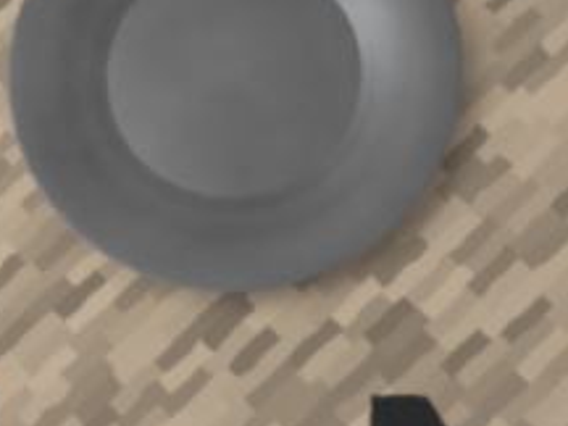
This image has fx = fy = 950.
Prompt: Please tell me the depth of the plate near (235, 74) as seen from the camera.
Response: 19.1 inches

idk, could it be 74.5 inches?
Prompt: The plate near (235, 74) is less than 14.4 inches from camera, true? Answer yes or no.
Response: no

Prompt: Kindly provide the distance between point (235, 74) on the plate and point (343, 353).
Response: 5.9 inches

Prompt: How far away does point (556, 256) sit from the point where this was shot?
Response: 18.5 inches

